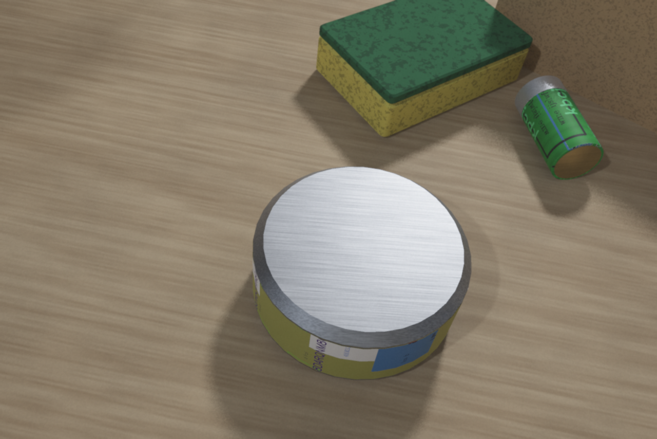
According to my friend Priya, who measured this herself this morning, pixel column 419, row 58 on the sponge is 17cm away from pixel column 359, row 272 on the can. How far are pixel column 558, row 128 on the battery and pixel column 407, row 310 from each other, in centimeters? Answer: I get 17.2cm.
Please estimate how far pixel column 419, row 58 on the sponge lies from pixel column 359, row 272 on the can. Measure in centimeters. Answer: It comes to 17cm.
